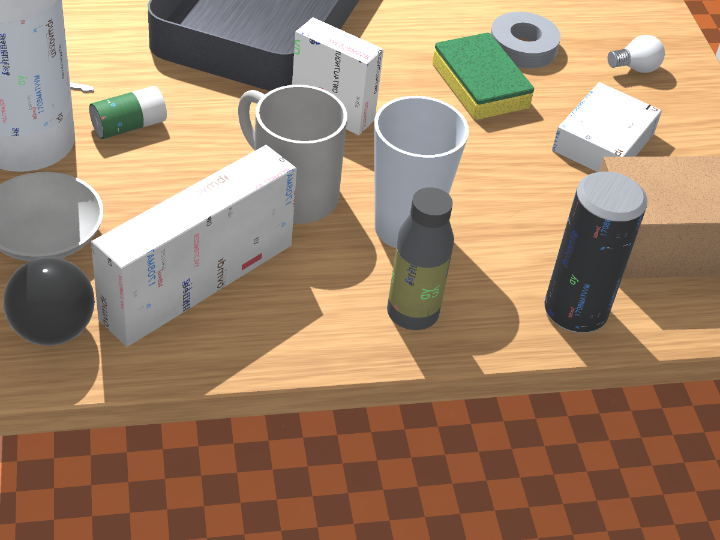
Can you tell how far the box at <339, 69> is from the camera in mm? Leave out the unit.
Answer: 1125
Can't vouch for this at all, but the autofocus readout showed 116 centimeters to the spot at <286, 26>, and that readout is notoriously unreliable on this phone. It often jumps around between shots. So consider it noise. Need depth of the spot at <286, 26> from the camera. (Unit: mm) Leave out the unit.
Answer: 1265
